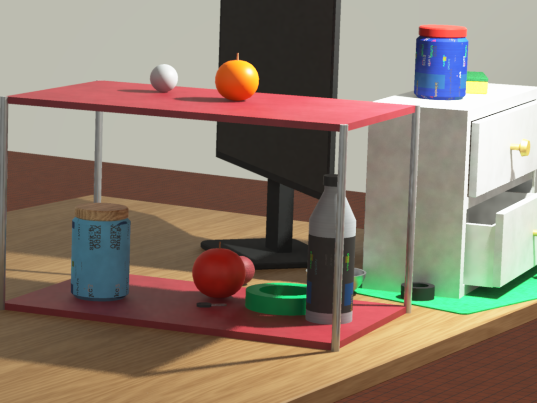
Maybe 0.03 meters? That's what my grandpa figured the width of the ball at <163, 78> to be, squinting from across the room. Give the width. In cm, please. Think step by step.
Depth ≈ 310.8 cm
Edges: (150, 78), (177, 78)
Apparent size = 177 - 150 = 27 px
Focal length ≈ 2180 px
Real size = depth · apparent size / focal length = 310.8 · 27 / 2180 = 3.8 cm
